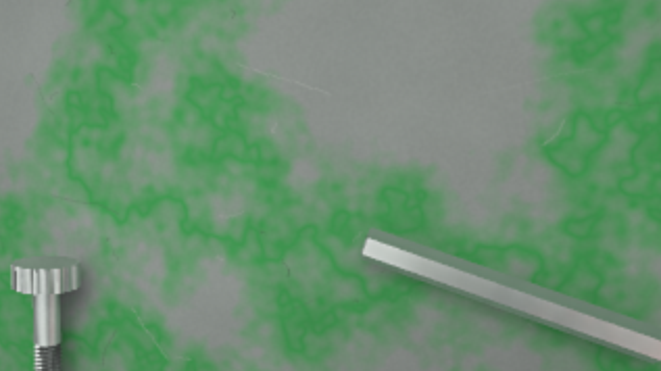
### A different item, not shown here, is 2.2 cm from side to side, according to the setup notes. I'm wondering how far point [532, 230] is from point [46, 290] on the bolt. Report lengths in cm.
9.8

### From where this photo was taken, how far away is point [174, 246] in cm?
15.6

